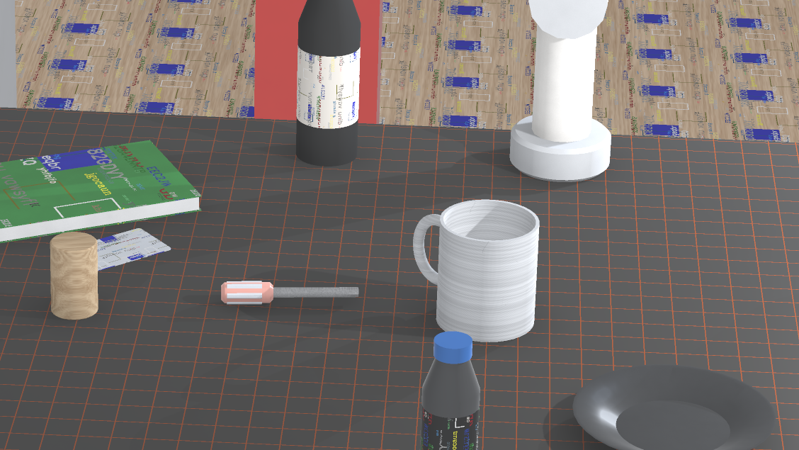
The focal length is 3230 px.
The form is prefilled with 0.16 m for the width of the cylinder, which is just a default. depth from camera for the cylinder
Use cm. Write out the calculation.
Physical span ≈ 4.0 cm
Endpoints: (50, 276), (97, 276)
Span in the image = 97 - 50 = 47 px
Distance = focal length × physical span / span in the image = 3230 × 4.0 / 47 = 274.9 cm
